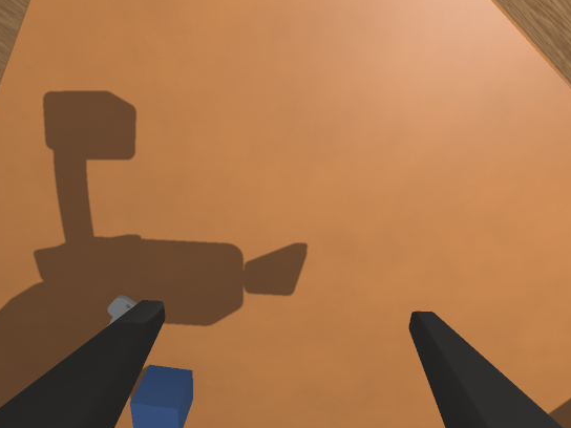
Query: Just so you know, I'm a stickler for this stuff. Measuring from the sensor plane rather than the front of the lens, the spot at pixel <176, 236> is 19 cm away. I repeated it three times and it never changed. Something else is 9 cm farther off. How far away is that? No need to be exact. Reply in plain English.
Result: That comes to 28 cm.
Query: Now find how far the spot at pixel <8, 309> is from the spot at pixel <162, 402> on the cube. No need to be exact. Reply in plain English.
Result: From the spot at pixel <162, 402> on the cube to the spot at pixel <8, 309> it is 11 cm.
